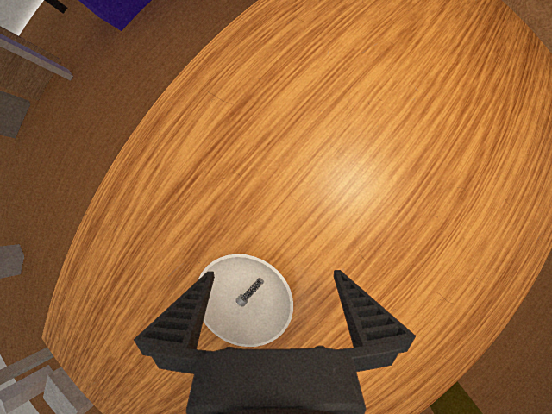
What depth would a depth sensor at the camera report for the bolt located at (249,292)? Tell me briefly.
Roughly 9.8 inches.
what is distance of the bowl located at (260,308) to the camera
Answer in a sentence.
It's 10.2 inches away.
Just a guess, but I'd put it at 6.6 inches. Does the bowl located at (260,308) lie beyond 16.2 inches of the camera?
No
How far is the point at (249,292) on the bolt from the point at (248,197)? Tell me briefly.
About 4 inches apart.
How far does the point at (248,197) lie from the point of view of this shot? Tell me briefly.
Around 10.4 inches.
